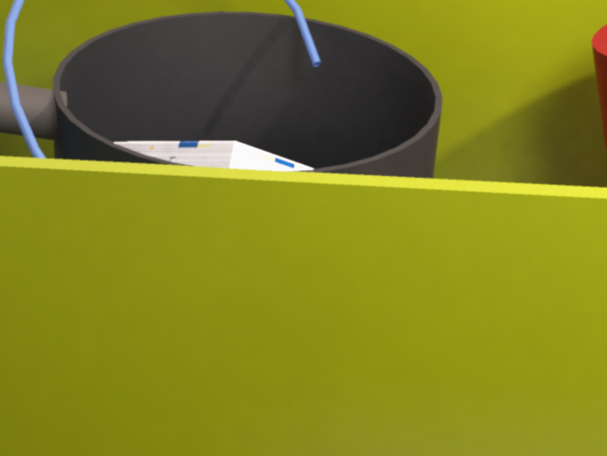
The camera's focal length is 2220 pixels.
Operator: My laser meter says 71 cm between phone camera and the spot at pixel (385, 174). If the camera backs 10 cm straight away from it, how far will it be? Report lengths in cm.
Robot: Going by the figure you gave, it's 81 cm.
